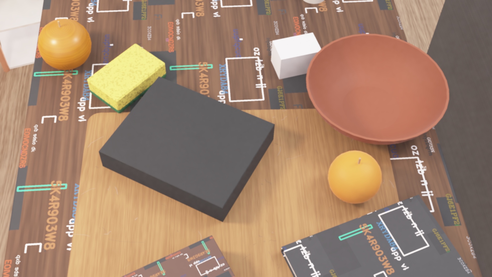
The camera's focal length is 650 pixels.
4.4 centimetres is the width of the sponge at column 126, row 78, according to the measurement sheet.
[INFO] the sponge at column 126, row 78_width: 4.4 centimetres
